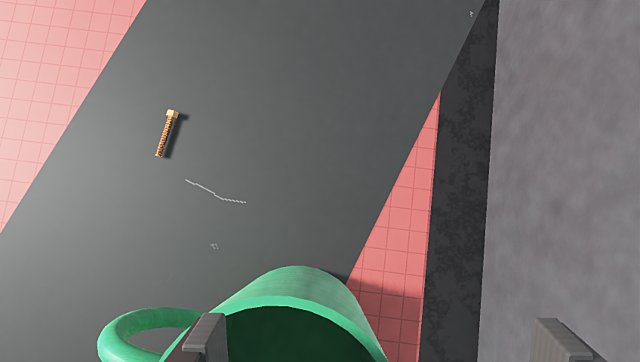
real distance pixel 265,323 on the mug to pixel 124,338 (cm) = 9
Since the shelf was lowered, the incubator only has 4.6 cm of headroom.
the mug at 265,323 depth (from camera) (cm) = 21.3
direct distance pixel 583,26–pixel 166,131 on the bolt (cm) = 72.8
